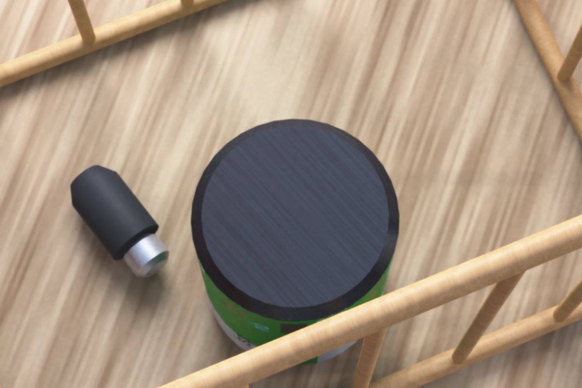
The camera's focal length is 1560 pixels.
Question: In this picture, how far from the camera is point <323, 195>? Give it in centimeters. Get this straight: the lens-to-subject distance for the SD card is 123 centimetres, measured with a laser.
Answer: 55.2

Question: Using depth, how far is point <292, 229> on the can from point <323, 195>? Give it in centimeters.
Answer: 1.6

